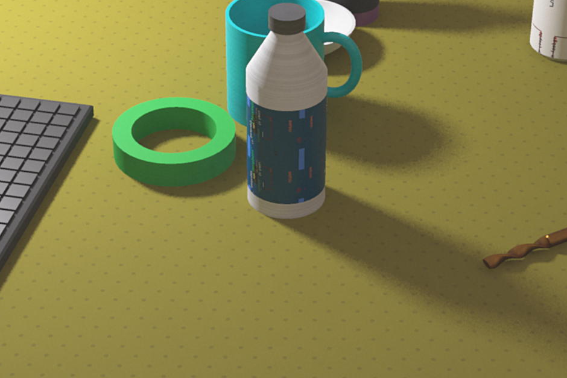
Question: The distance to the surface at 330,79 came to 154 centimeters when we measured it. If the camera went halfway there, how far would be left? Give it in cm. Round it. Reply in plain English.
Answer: That comes to 77 centimeters.

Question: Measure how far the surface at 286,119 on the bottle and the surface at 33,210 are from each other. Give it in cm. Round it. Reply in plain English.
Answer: Straight line: 23 centimeters.

